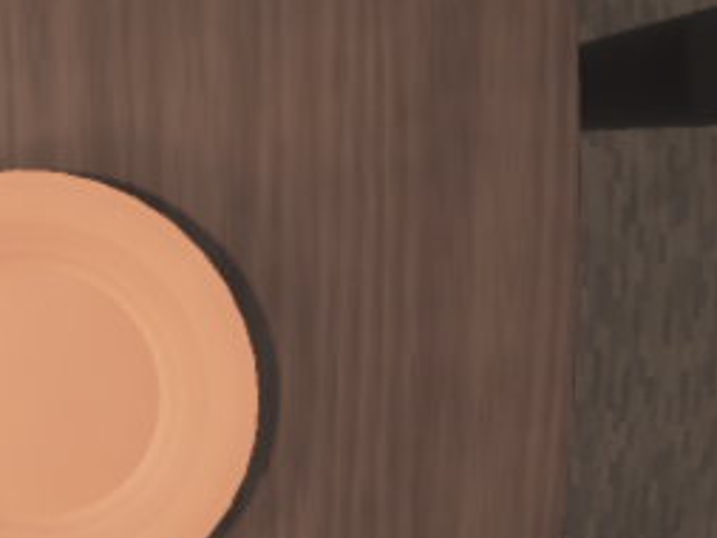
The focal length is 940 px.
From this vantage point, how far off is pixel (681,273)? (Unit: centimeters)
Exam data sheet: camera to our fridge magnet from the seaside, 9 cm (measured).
132.1 cm
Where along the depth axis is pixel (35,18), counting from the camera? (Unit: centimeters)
40.2 cm
